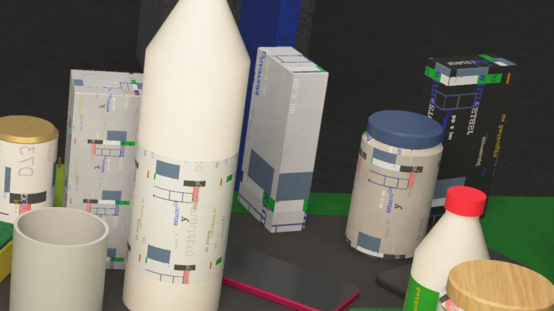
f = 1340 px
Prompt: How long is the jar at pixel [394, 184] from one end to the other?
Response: 150 millimeters.

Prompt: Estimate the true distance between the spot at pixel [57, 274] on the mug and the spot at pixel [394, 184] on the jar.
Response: 380 millimeters.

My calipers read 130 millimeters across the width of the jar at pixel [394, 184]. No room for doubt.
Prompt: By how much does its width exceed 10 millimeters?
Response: 120 millimeters.

